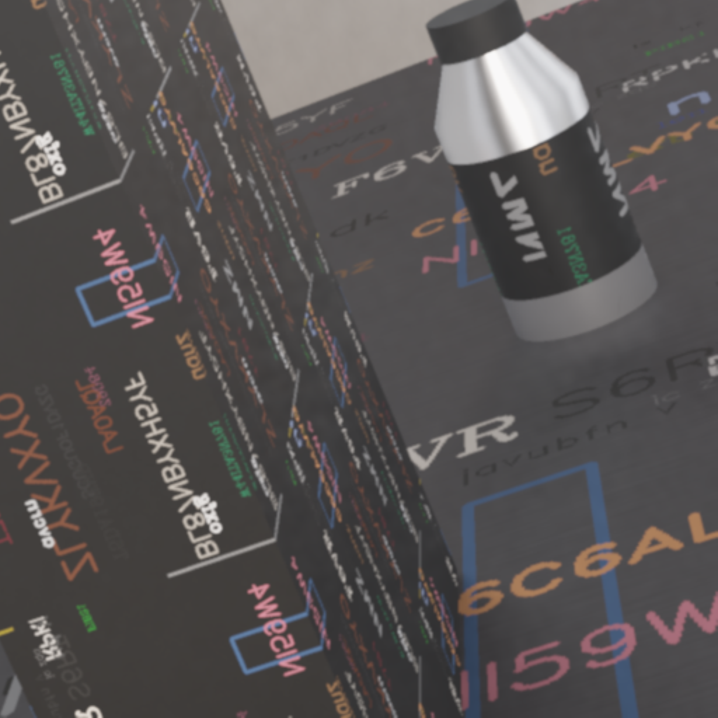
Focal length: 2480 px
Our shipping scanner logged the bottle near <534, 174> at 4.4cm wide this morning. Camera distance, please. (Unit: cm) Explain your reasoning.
True size: about 4.4 cm (given)
Edge pixels: (460, 192), (600, 137)
Apparent size = sqrt((600 - 460)^2 + (192 - 137)^2) = 150 px
Depth = focal length * true size / apparent size = 2480 * 4.4 / 150 = 72.7 cm
